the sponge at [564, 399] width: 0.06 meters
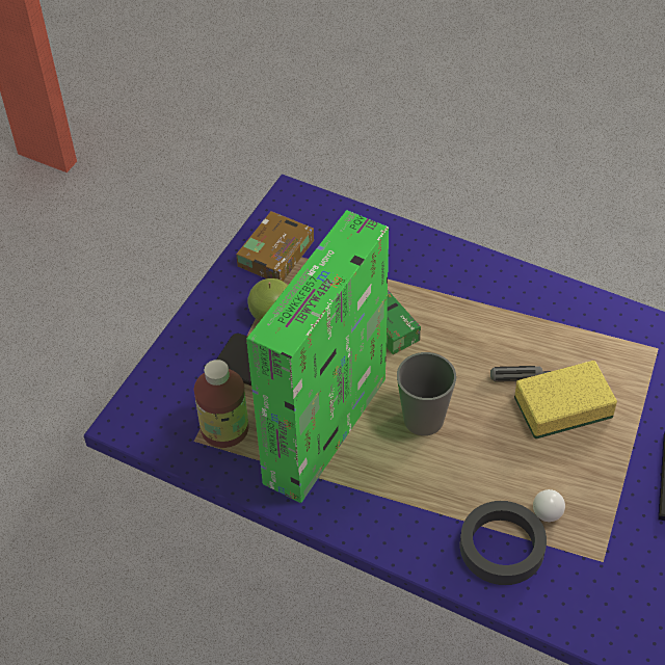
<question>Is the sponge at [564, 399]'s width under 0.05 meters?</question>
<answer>no</answer>
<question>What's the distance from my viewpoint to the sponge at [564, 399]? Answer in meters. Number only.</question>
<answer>1.29</answer>
